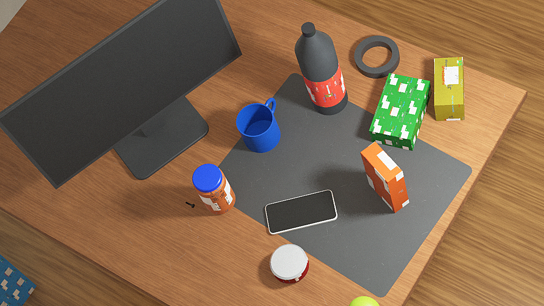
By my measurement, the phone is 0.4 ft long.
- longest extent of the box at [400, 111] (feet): 0.4
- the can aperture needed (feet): 0.2
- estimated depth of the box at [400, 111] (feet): 6
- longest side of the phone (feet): 0.4
